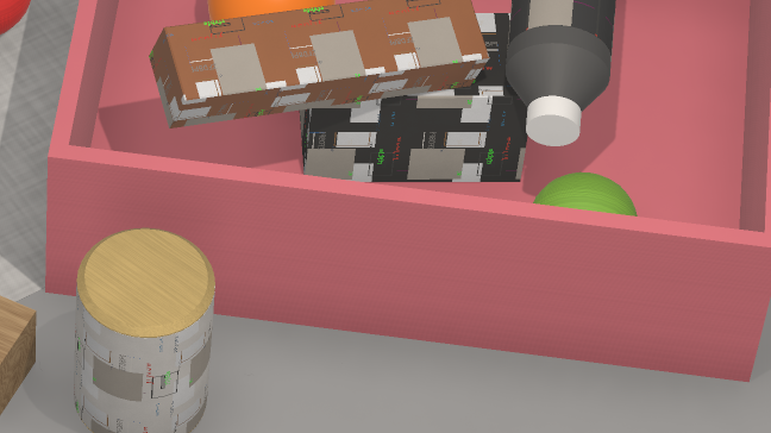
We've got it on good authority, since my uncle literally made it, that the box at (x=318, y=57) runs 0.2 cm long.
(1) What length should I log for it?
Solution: About 0.2 m, going by the photo. Is 0.2 cm a typo?
